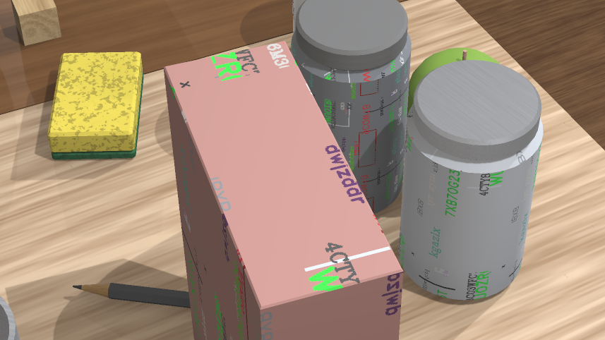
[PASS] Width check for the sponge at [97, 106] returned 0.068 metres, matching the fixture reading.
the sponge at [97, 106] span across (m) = 0.068
